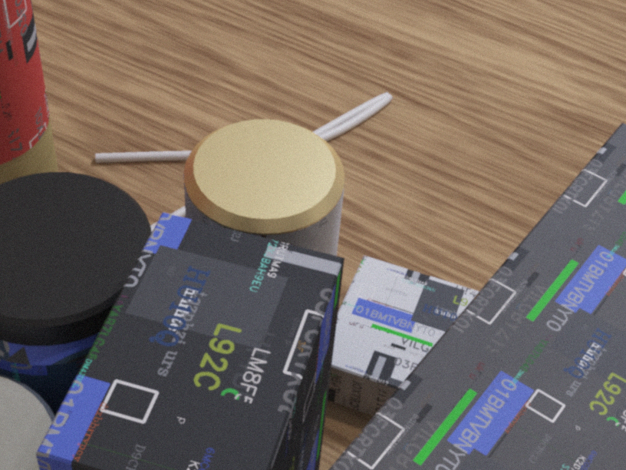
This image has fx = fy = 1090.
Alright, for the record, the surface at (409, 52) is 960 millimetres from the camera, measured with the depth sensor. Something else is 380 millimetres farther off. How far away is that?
1340 millimetres

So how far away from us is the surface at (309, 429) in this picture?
about 540 millimetres

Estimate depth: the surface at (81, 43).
about 944 millimetres

